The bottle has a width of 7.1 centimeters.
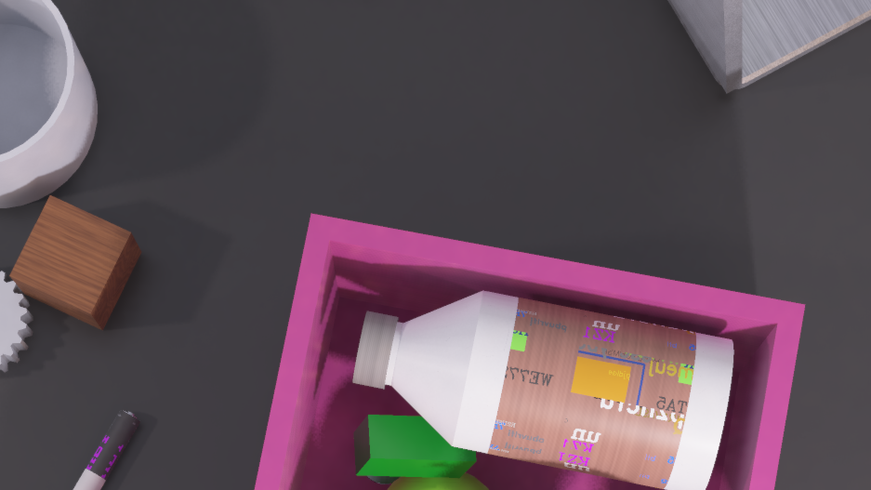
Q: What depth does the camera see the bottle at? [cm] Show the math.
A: Physical size = 7.1 cm (your figure)
Edge pixels: (526, 460), (557, 305)
Apparent size = sqrt((557 - 526)^2 + (460 - 305)^2) = 158 px
Focal length ≈ 2420 px
Distance from the camera = focal length * physical size / apparent size = 2420 * 7.1 / 158 = 108.7 cm
